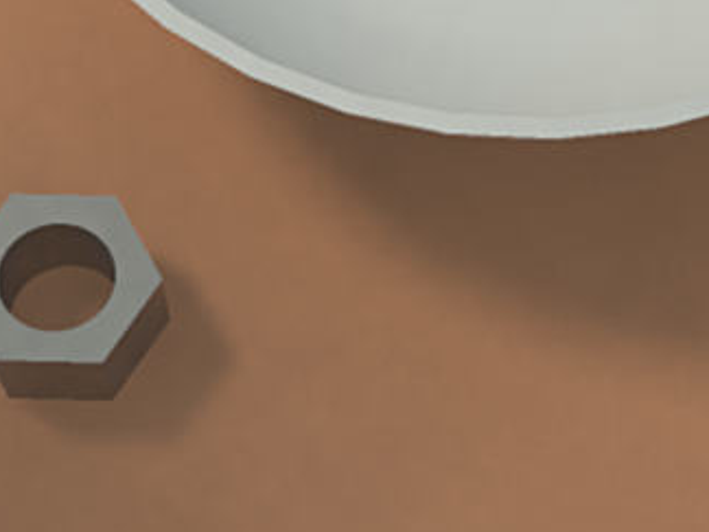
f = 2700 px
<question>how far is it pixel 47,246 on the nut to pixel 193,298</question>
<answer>0.9 inches</answer>
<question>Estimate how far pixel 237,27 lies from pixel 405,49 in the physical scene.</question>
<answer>1.1 inches</answer>
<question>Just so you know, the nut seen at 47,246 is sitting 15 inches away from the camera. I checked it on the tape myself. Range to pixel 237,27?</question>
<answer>14.9 inches</answer>
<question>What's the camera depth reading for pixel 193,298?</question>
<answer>15.2 inches</answer>
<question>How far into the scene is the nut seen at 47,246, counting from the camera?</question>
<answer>15 inches</answer>
